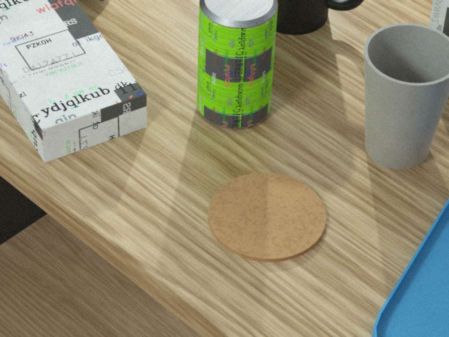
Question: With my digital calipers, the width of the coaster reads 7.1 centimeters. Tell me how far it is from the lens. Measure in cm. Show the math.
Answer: Physical size = 7.1 cm, as given
Opposite edges: (208, 217), (325, 217)
Apparent size = 325 - 208 = 117 px
Focal length ≈ 1400 px
Depth = focal length * physical size / apparent size = 1400 * 7.1 / 117 = 85.0 cm
